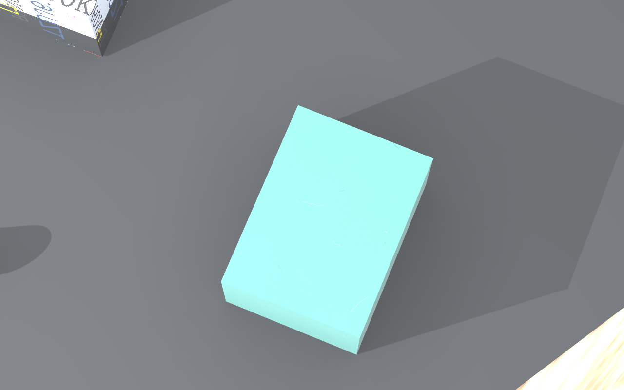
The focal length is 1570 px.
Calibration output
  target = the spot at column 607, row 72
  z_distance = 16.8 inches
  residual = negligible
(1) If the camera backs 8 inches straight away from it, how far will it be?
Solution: 24.8 inches
